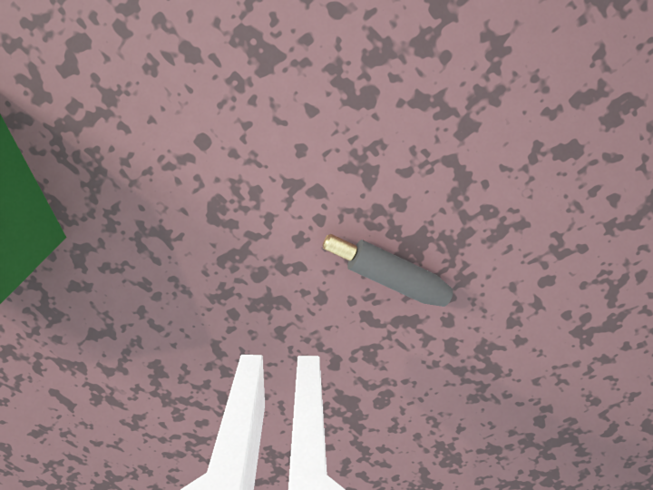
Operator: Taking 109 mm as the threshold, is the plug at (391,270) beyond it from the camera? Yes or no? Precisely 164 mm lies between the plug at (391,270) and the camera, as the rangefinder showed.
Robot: yes
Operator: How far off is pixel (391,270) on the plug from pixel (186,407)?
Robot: 106 mm
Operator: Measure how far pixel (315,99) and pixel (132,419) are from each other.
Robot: 151 mm
